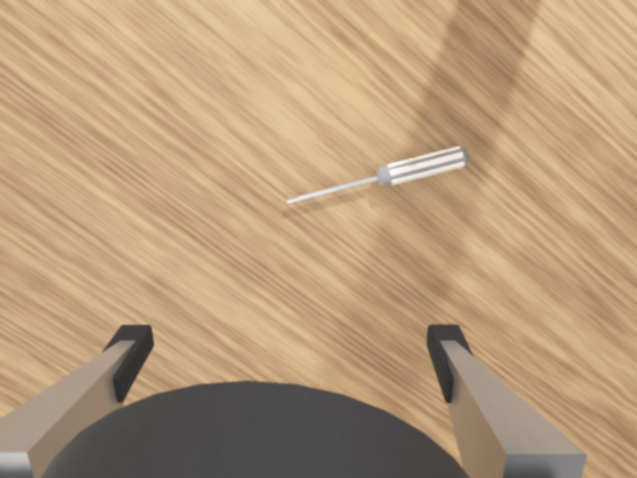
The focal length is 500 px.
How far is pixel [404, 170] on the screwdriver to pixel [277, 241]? It comes to 125 mm.
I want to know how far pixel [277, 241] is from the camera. 434 mm or so.
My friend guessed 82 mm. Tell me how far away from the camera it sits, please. 434 mm, roughly.
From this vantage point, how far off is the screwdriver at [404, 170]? That's 392 mm.
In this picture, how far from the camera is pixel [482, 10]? 366 mm.
